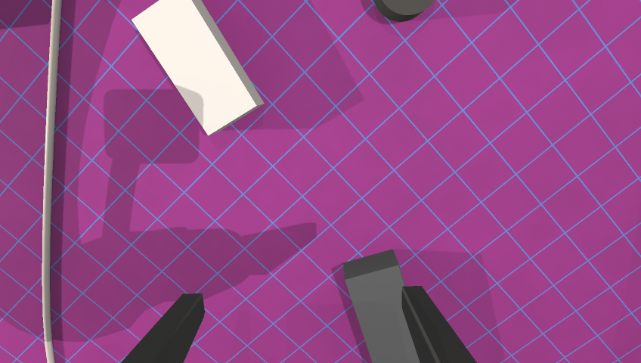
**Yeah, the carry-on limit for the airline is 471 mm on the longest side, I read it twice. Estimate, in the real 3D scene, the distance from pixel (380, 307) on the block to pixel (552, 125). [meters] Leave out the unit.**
0.168

